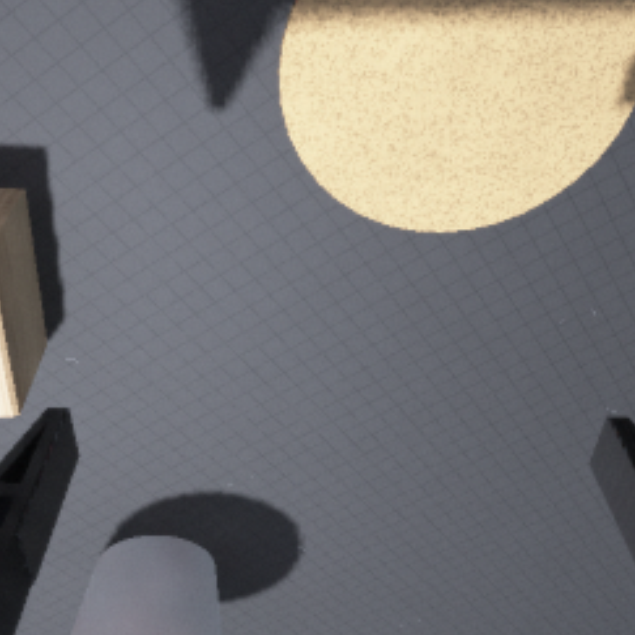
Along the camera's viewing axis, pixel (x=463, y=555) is 13.2 inches out.
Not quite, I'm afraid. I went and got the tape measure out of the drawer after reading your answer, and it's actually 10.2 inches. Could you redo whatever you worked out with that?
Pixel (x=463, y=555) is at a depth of 10.2 inches.
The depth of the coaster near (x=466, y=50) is 4.8 inches.
